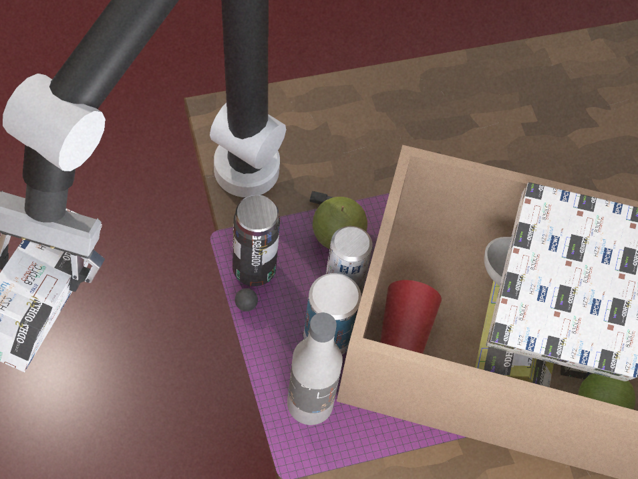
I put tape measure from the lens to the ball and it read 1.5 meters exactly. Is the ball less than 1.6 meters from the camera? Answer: Yes
